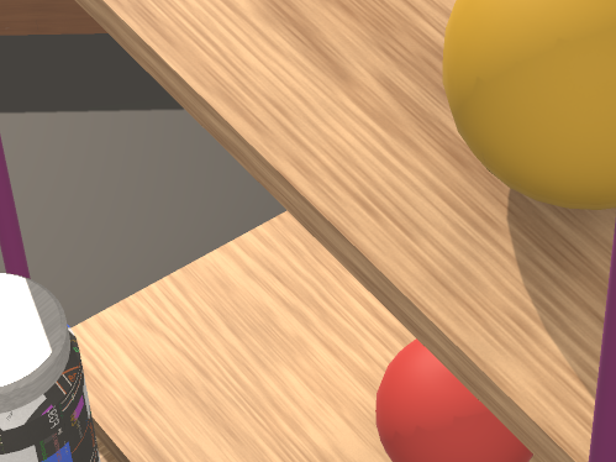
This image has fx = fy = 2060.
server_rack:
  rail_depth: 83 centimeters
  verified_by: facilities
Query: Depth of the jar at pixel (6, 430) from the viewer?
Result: 78.4 centimeters
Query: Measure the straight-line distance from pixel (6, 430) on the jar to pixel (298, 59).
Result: 22 centimeters
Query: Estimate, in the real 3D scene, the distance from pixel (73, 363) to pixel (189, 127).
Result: 27.7 centimeters
